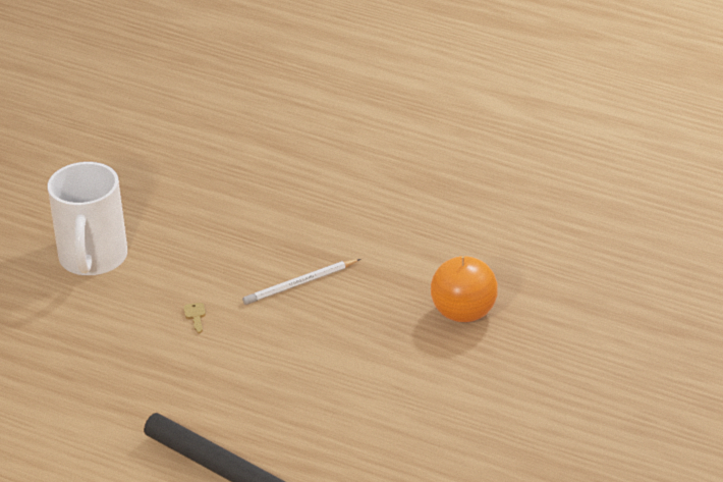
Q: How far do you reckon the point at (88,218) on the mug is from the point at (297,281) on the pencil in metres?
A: About 0.22 metres apart.
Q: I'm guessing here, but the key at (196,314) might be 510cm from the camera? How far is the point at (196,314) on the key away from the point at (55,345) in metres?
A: 0.14 metres
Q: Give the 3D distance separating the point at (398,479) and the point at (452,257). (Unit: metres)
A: Around 0.33 metres, point to point.
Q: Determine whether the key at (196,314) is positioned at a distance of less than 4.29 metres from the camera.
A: Yes.
